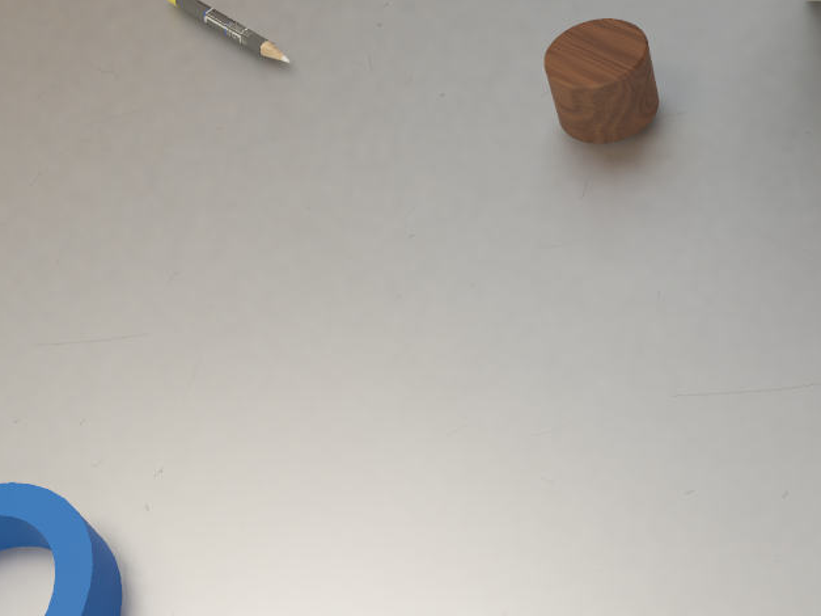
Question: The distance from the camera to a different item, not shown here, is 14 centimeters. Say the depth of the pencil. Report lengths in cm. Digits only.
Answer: 70

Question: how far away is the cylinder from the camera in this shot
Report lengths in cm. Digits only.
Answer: 56

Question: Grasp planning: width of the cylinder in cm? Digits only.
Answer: 5

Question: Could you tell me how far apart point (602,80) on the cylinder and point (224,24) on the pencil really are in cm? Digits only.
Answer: 25

